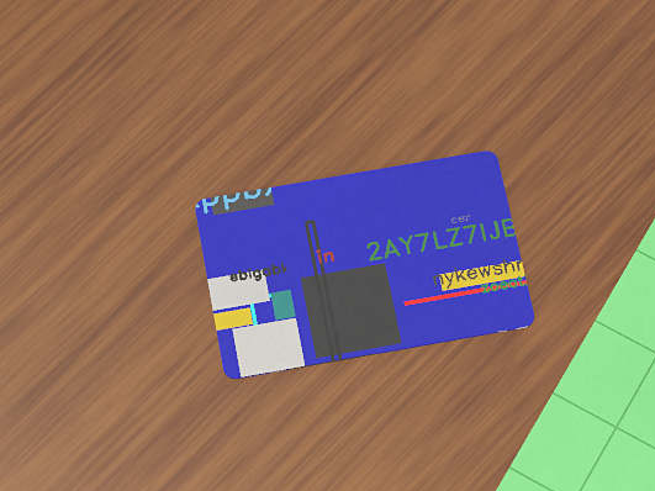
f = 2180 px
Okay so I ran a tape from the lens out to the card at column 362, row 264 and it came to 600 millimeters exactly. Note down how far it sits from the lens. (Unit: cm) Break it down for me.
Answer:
Distance = 60.0 cm (as stated)
No estimate is needed, so the answer is 60.0 cm.
